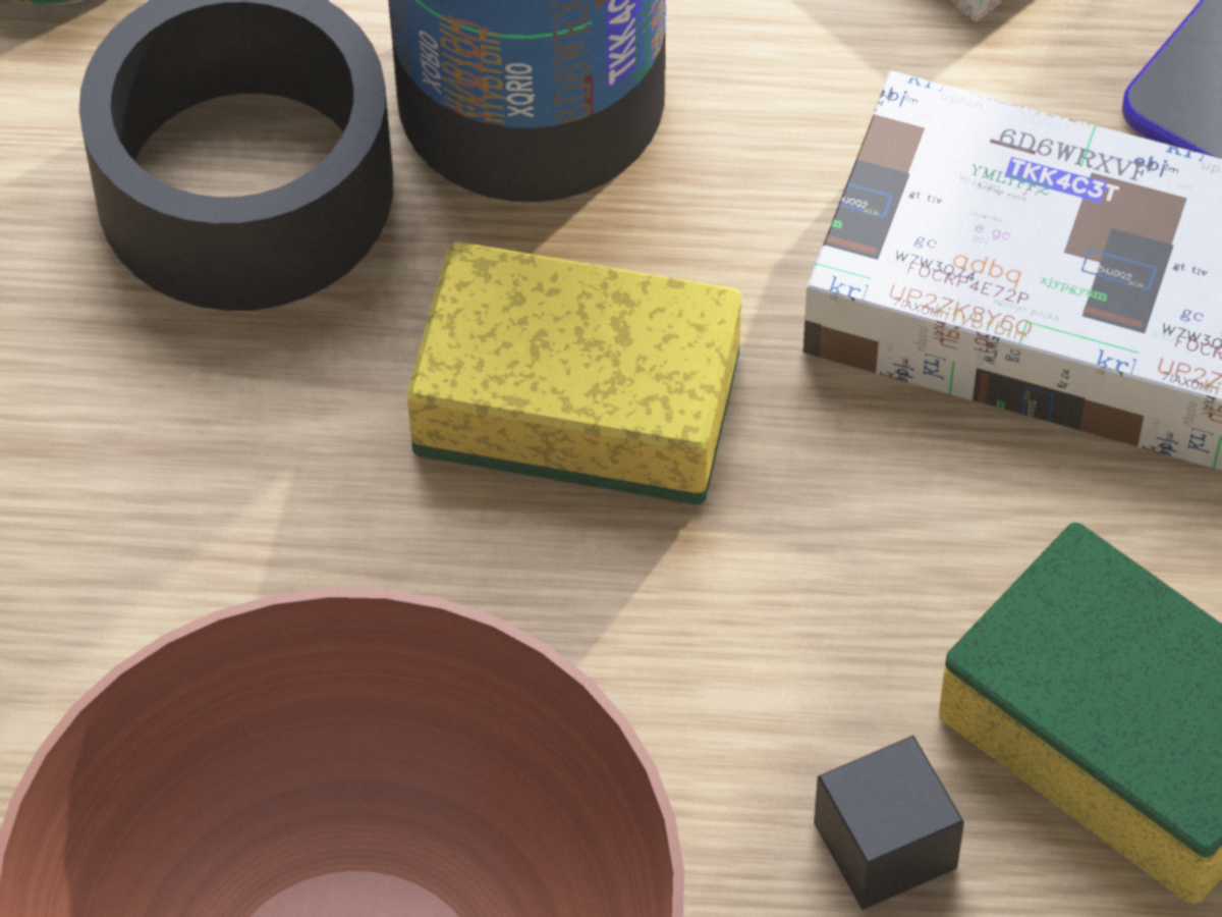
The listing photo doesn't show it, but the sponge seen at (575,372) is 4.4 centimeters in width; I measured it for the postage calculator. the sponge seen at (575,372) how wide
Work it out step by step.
Real size ~ 4.4 cm, as given
No estimate is needed, so the answer is 4.4 cm.
